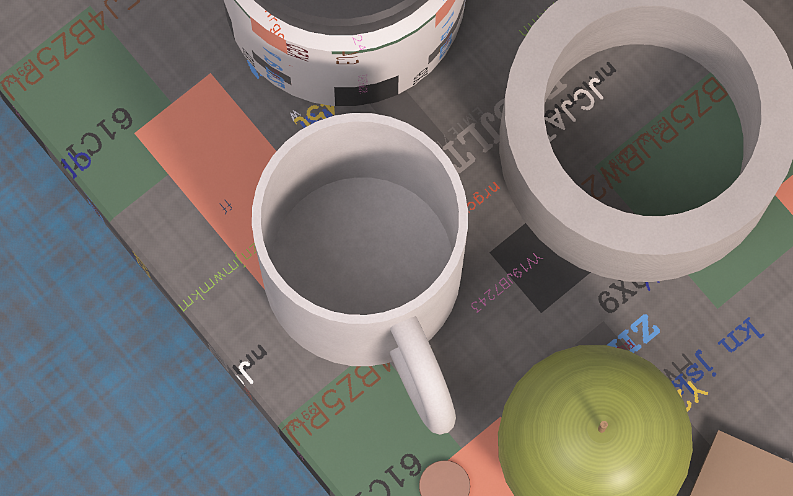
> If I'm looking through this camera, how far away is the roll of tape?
939 millimeters
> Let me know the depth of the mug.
982 millimeters
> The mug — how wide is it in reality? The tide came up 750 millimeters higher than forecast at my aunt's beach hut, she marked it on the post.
69 millimeters
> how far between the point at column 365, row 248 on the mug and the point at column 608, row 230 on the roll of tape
95 millimeters
